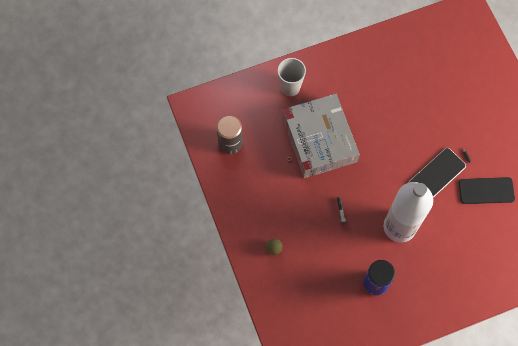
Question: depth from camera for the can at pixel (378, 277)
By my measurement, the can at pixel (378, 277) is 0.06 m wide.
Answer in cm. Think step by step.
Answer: Physical size = 6.0 cm (given)
Edge pixels: (367, 270), (390, 285)
Size in pixels = √((390 - 367)² + (285 - 270)²) = 27 px
Focal length ≈ 880 px
Distance from the camera = focal length × physical size / size in pixels = 880 × 6.0 / 27 = 195.6 cm
